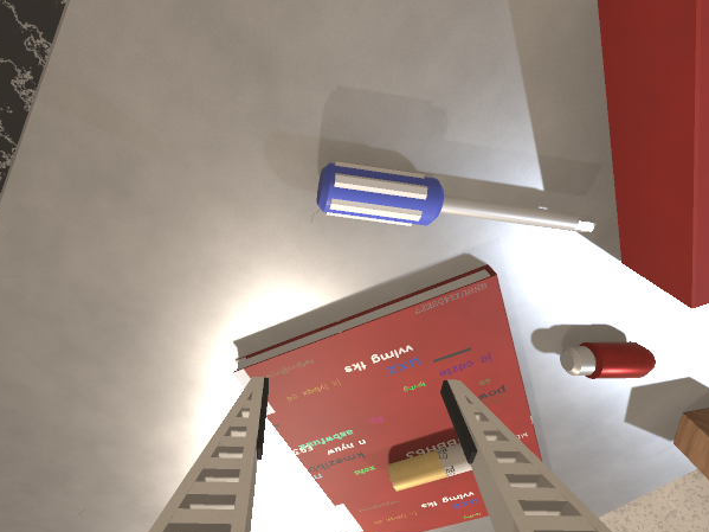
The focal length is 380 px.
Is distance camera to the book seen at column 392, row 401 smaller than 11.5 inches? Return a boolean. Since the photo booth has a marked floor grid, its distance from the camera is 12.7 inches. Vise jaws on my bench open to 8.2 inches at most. false
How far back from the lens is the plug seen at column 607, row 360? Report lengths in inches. Depth: 12.4 inches.
